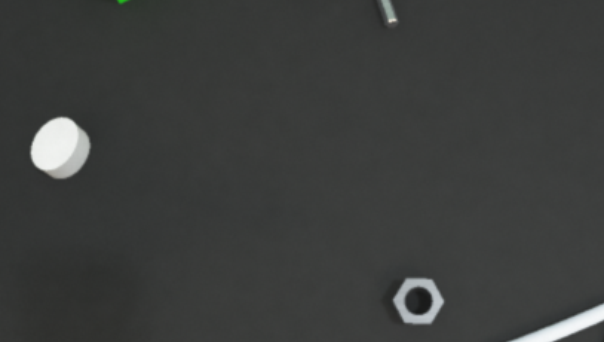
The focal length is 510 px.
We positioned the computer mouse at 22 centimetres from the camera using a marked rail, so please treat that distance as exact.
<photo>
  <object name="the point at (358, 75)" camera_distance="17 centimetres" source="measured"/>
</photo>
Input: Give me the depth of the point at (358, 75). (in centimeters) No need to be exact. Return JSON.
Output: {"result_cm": 17}
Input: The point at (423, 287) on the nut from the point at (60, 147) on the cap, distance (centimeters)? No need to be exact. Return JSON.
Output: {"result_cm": 13}
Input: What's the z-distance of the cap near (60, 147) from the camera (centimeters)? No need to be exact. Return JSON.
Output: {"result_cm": 17}
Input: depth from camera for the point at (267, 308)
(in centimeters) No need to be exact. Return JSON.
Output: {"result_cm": 14}
